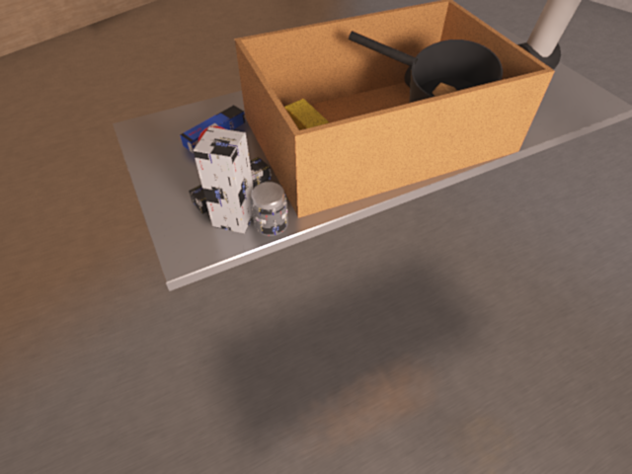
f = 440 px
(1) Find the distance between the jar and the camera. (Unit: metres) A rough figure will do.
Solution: 0.87 m
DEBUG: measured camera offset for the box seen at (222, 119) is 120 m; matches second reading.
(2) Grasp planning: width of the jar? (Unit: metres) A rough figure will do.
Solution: 0.07 m
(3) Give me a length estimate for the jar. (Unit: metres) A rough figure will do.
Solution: 0.11 m
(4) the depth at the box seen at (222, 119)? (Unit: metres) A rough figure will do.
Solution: I think there's been a mix-up: it looks like 1.14 m, not 120 m.
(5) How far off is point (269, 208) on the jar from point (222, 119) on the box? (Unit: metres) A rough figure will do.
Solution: 0.39 m
